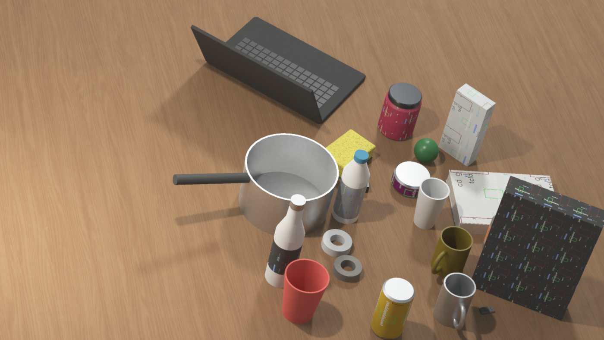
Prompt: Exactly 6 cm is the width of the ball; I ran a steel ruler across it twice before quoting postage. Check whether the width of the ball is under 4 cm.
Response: no

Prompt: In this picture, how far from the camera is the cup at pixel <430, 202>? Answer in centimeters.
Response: Depth: 379 cm.

